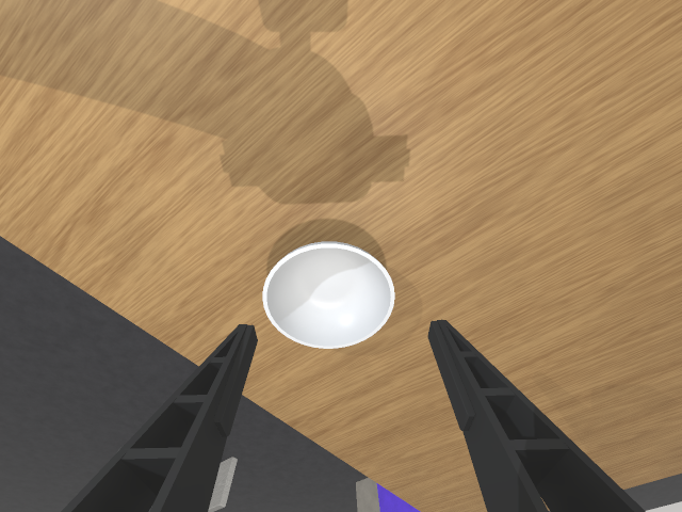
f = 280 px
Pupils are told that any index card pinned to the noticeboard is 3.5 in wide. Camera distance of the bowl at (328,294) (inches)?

9.3 in.

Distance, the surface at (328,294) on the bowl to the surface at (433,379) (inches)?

6.4 in.

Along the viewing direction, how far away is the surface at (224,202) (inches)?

7.8 in.

